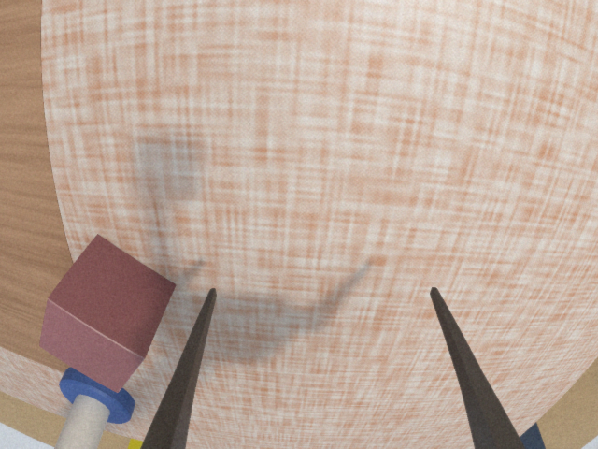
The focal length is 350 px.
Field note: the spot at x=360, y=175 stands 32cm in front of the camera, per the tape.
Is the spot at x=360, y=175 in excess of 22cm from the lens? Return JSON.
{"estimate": true}
